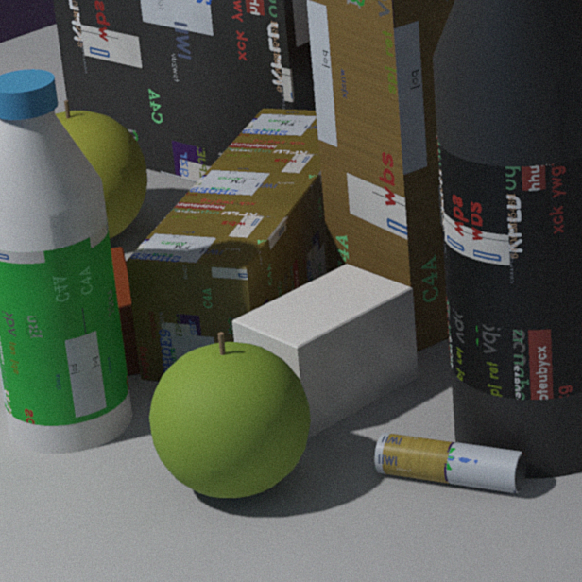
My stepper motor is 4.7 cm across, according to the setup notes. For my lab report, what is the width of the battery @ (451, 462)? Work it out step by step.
Distance ≈ 90.7 cm
Endpoints: (447, 482), (453, 442)
Span in pixels = √((453 - 447)² + (482 - 442)²) = 40 px
Focal length ≈ 2060 px
Physical span = distance × span in pixels / focal length = 90.7 × 40 / 2060 = 1.8 cm
